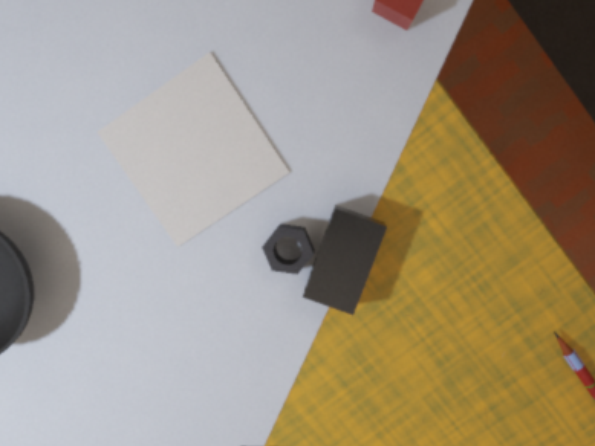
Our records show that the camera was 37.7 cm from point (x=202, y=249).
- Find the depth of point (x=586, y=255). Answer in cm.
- The depth is 99.5 cm.
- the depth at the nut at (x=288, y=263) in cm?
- It's 36.1 cm away.
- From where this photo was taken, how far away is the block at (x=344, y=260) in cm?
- That's 34.5 cm.
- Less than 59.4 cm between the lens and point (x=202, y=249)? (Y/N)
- Y
